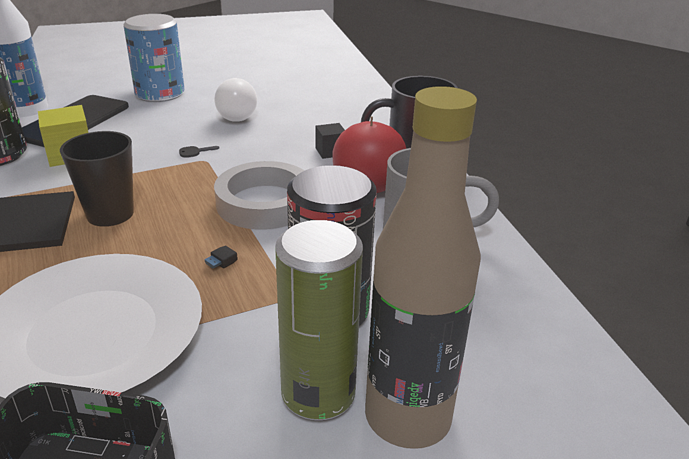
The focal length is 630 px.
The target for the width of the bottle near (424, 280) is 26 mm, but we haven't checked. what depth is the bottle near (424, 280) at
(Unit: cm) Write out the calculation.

Physical size ≈ 5.8 cm
Edges: (374, 263), (478, 271)
Size in the image = √((478 - 374)² + (271 - 263)²) = 104 px
Distance from the camera = focal length × physical size / size in the image = 630 × 5.8 / 104 = 35.1 cm
